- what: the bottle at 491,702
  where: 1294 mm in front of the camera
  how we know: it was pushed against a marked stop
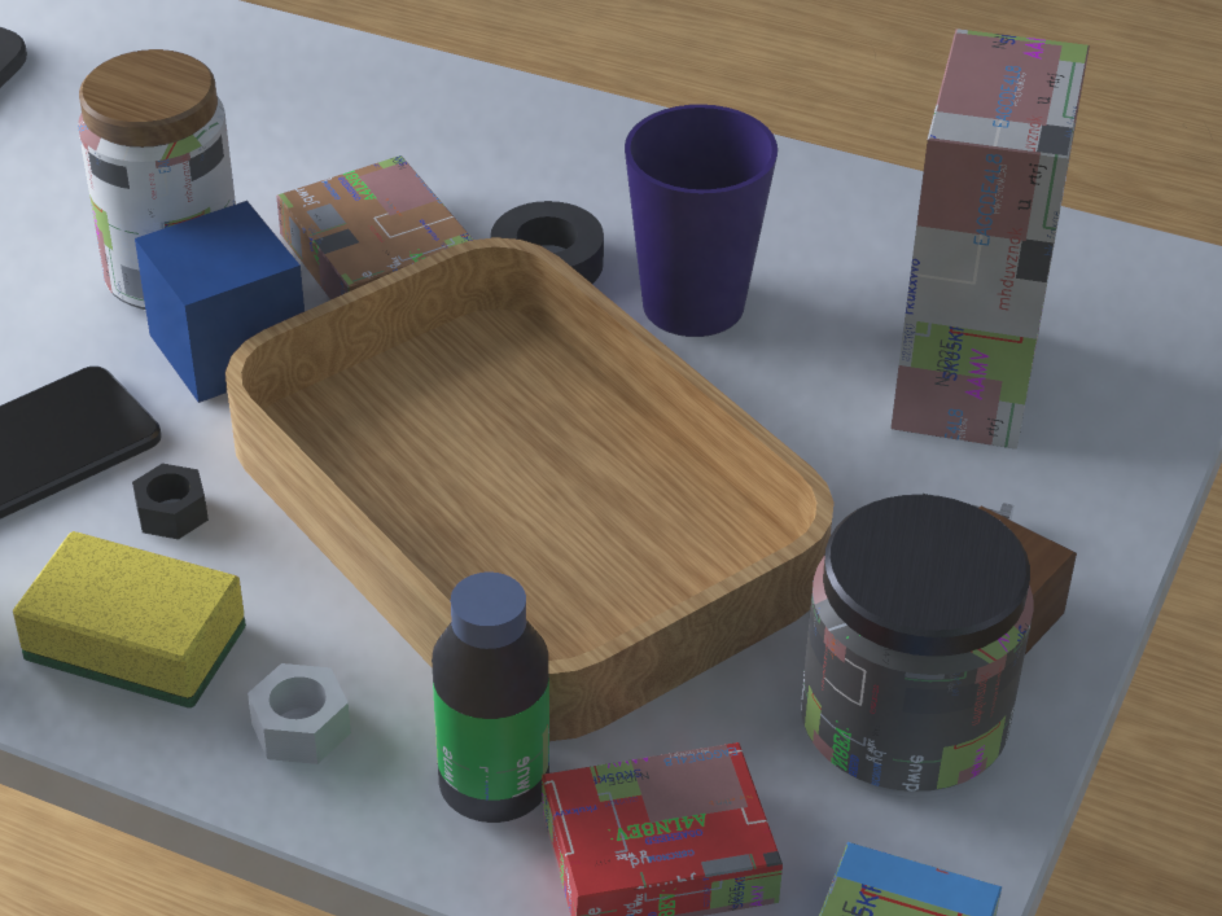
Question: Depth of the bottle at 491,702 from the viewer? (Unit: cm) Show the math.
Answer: Distance from the camera = 129.4 cm (your figure)
There's nothing to calculate: the depth is 129.4 cm.
